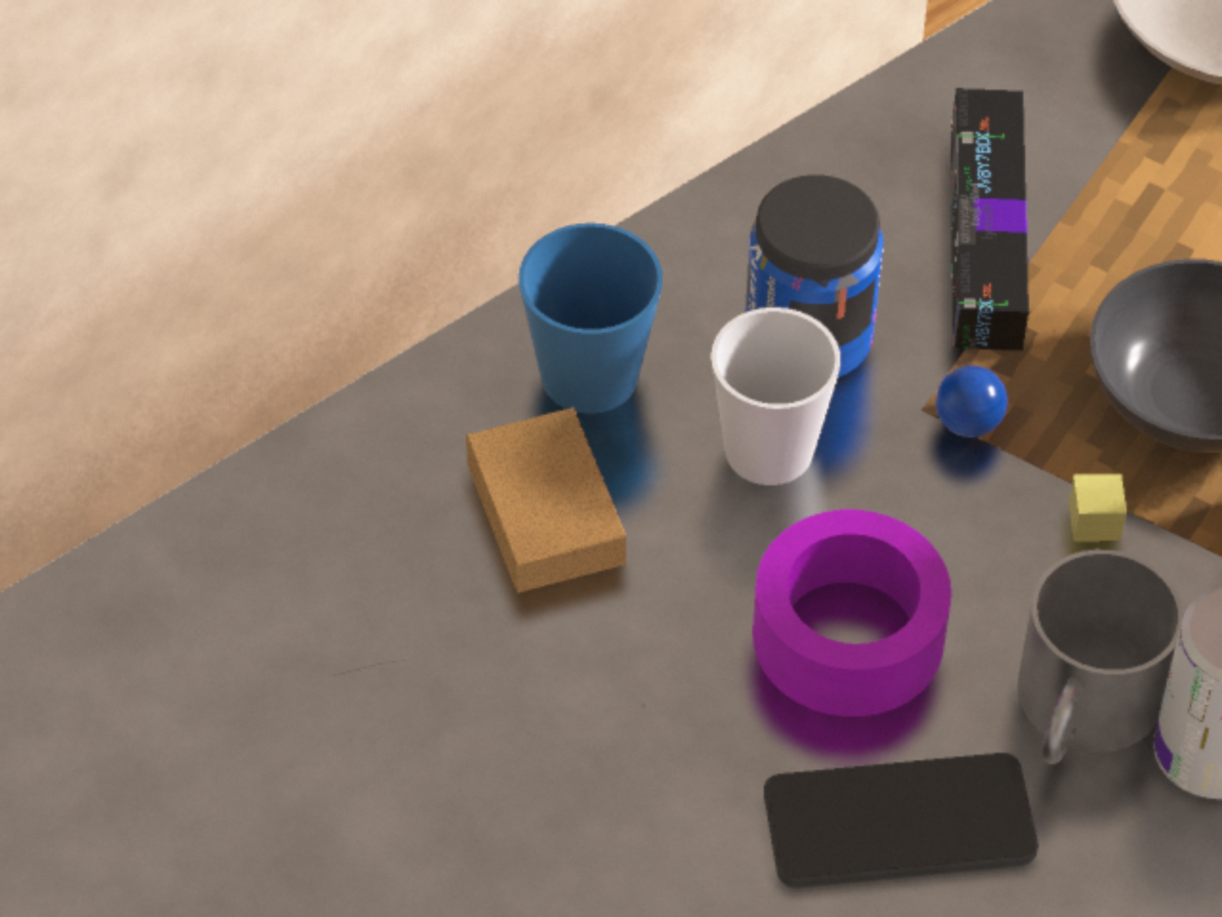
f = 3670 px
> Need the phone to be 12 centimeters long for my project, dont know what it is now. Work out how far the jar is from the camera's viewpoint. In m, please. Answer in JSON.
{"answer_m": 2.15}
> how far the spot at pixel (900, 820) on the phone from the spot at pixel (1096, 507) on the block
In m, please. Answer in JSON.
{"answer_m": 0.24}
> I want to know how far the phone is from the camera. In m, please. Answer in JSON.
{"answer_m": 2.04}
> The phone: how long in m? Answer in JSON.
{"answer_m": 0.15}
